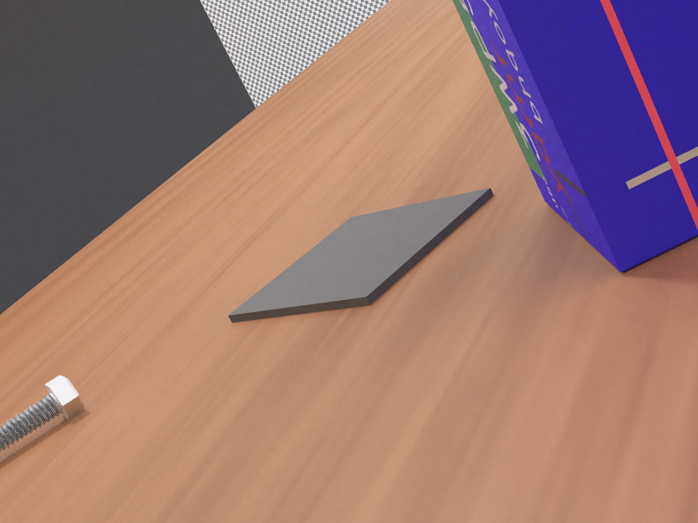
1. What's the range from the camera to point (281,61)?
around 3979 millimetres
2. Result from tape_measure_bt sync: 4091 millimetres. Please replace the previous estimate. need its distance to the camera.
4091 millimetres
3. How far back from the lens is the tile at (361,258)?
around 293 millimetres
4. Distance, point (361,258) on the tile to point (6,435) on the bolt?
around 94 millimetres
